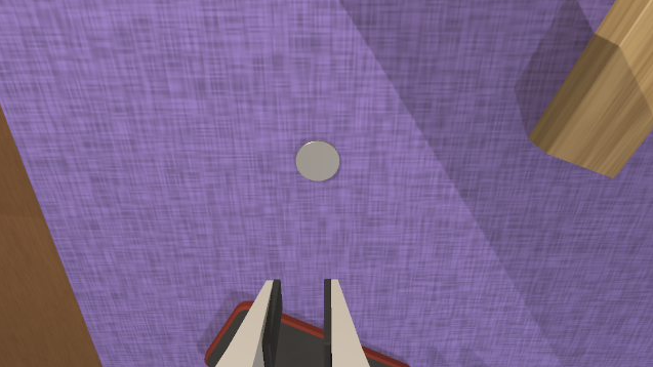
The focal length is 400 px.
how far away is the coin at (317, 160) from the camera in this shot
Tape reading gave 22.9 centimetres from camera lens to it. 22.9 centimetres
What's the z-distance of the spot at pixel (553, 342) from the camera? 30.7 centimetres
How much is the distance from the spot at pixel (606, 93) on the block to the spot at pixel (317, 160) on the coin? 14.7 centimetres
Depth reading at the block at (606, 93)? 19.3 centimetres
